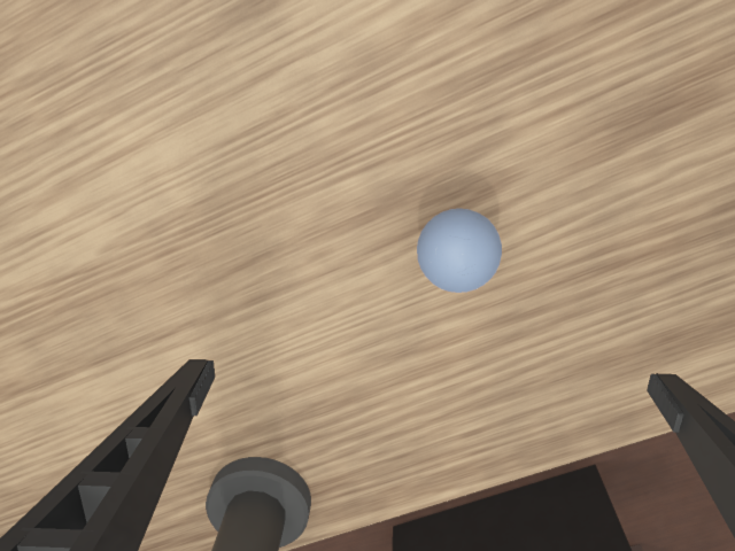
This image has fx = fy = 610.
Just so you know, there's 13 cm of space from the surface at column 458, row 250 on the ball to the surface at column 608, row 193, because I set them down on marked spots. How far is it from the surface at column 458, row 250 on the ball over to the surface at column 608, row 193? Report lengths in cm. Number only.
13
